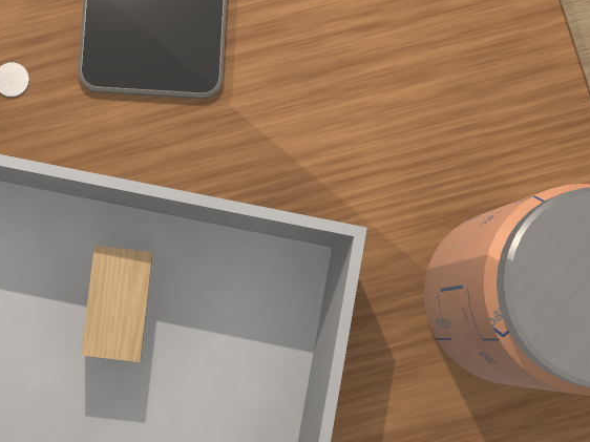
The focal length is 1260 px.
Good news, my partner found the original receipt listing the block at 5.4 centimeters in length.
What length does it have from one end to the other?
5.4 centimeters
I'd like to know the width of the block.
2.9 centimeters
